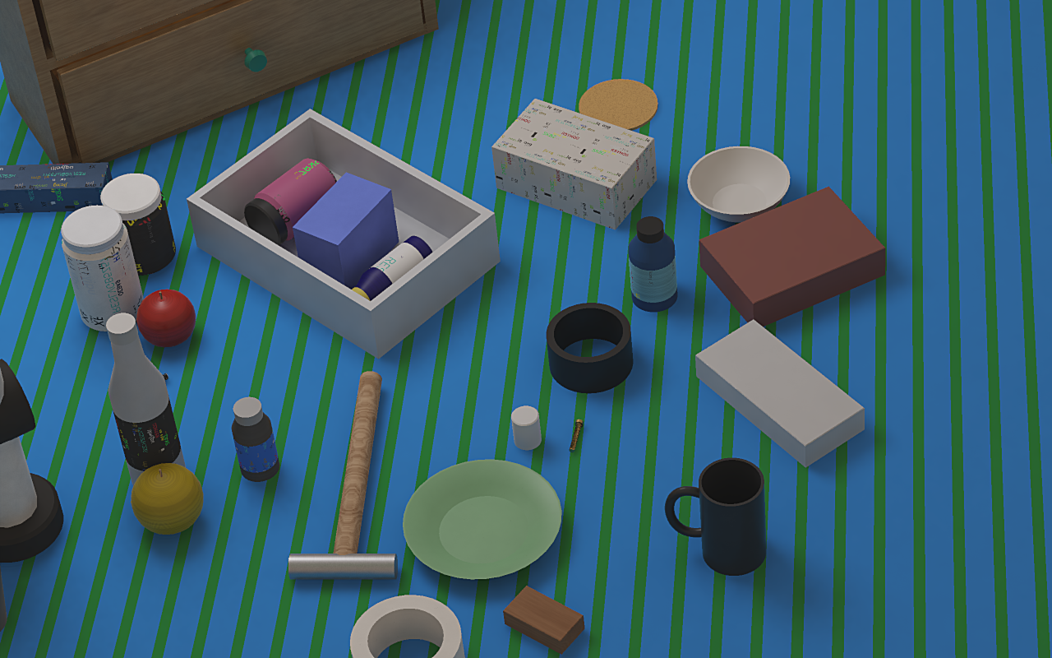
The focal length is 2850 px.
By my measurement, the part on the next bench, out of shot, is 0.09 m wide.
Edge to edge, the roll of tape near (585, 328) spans 0.09 m.
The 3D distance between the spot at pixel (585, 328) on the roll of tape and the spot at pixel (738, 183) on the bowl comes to 0.3 m.
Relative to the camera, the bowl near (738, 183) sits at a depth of 3.32 m.
